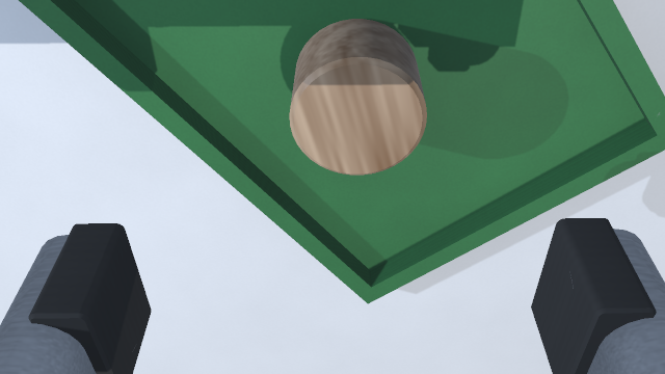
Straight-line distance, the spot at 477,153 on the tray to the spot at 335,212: 5 cm.
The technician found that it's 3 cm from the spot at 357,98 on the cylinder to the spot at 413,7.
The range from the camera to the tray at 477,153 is 17 cm.
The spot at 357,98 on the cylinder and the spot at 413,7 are 3 cm apart.
